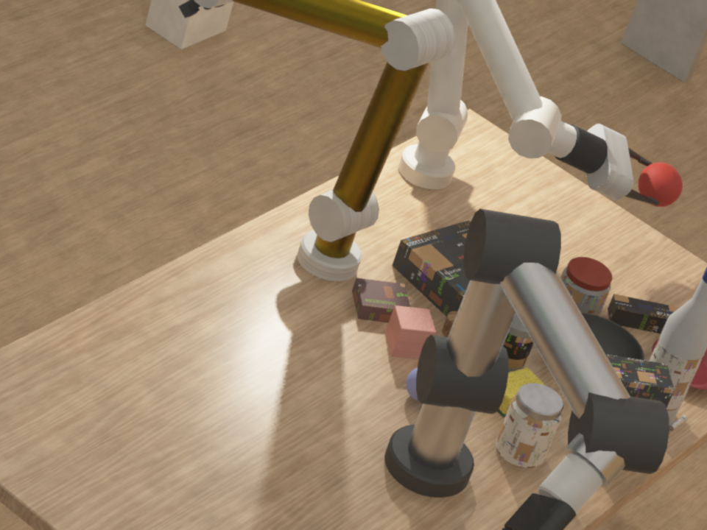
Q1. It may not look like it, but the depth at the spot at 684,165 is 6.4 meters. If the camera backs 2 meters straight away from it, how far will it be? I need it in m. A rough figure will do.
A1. 8.4 meters

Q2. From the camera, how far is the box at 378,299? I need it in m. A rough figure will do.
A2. 4 meters

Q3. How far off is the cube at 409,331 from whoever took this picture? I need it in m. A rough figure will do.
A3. 3.9 meters

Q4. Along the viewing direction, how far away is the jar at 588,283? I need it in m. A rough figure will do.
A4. 4.1 meters

